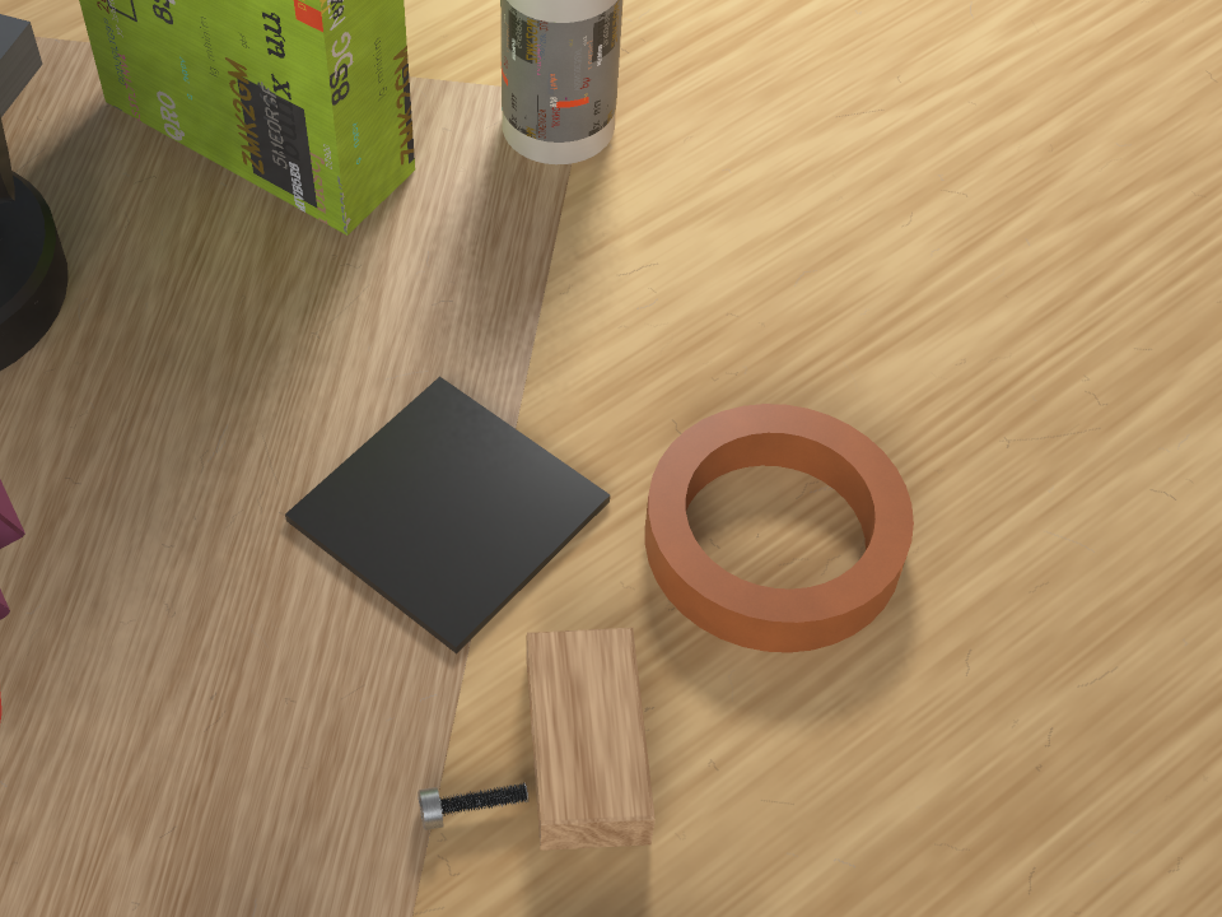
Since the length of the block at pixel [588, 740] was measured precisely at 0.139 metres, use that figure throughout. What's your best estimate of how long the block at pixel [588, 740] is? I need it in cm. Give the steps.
True size ~ 13.9 cm (given)
There's nothing to calculate: the length is 13.9 cm.
